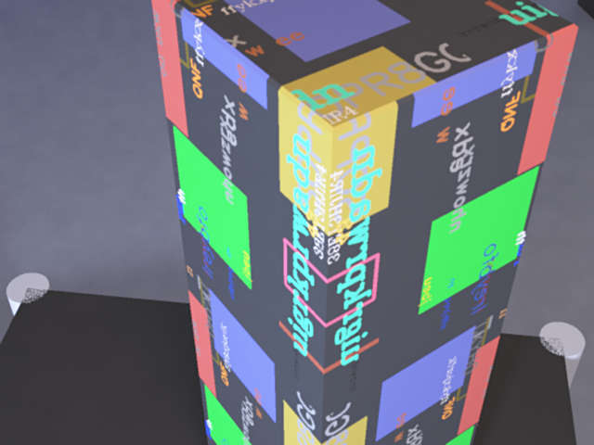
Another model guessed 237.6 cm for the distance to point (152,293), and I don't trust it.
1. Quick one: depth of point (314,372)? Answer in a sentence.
The scene depth at point (314,372) is 20.5 cm.
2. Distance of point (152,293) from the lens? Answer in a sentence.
Point (152,293) has a depth from the camera of 185.9 cm.
